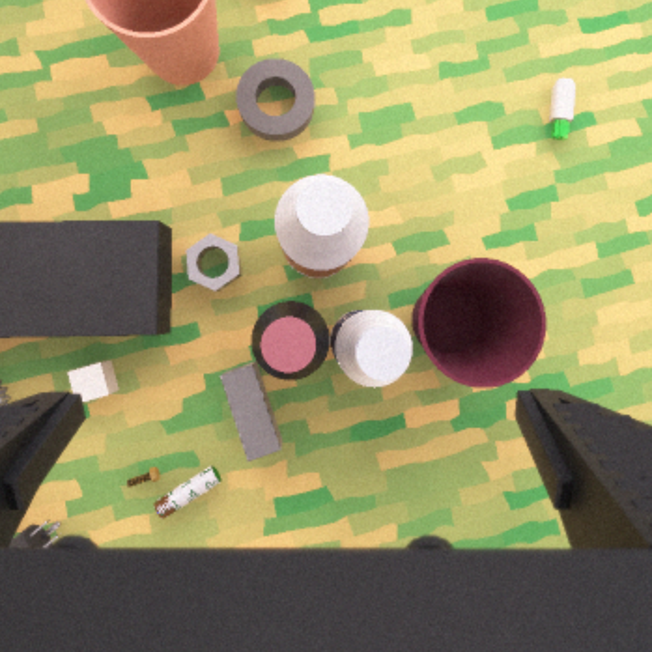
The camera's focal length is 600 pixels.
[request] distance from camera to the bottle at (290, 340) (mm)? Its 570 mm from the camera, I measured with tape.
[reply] 570
